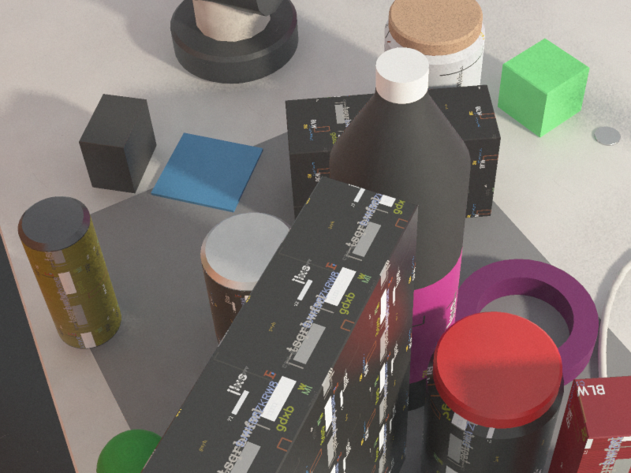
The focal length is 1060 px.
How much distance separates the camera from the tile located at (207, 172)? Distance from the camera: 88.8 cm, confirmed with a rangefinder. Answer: 88.8 cm
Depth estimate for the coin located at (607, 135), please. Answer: approx. 89.8 cm
